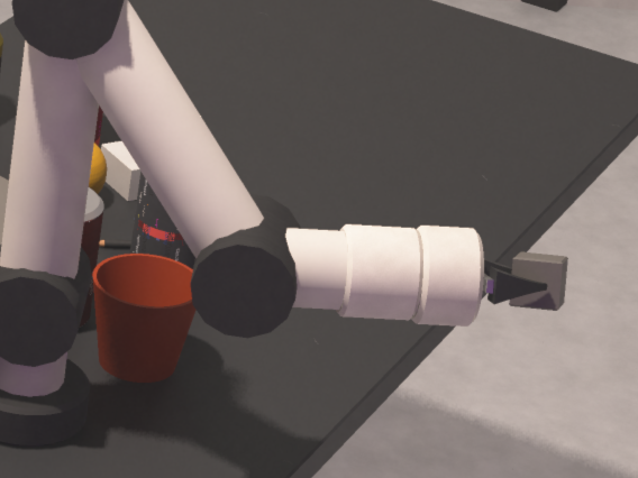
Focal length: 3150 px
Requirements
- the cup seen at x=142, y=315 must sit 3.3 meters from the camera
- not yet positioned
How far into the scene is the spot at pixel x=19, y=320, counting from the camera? Close to 2.37 meters.
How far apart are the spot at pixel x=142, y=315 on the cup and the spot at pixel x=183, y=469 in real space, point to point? Around 0.14 meters.
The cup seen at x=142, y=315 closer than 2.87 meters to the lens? yes
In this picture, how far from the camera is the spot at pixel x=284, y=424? 2.5 meters.
